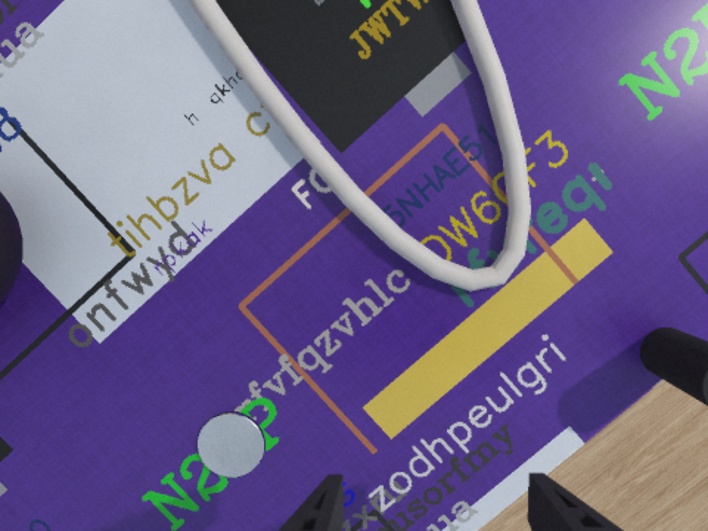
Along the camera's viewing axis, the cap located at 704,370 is 109 mm out.
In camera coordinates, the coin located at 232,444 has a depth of 156 mm.
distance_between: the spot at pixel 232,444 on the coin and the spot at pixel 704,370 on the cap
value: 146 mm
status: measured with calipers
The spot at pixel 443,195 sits 145 mm from the camera.
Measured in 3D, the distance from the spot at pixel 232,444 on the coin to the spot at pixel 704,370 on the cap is 146 mm.
